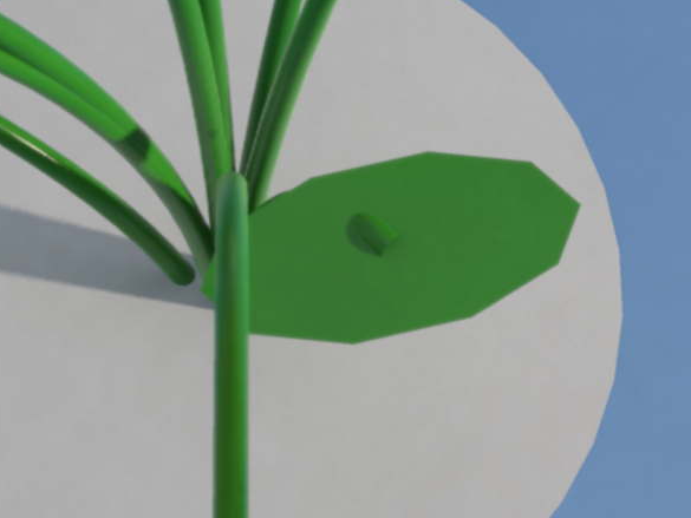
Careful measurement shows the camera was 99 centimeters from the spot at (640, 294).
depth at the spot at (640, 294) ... 99 centimeters
